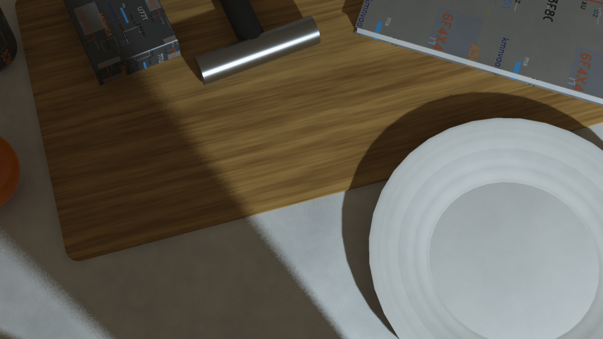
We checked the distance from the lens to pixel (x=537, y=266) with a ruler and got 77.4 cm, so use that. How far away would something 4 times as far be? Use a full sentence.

That comes to 309.6 cm.

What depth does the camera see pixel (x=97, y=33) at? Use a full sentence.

Seen from the camera, pixel (x=97, y=33) lies at a depth of 81.8 cm.

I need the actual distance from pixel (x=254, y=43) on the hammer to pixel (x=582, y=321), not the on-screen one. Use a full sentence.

The vector from pixel (x=254, y=43) on the hammer to pixel (x=582, y=321) has a length of 36 cm.

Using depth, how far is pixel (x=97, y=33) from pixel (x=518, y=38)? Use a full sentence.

The straight-line distance between pixel (x=97, y=33) and pixel (x=518, y=38) is 37.3 cm.

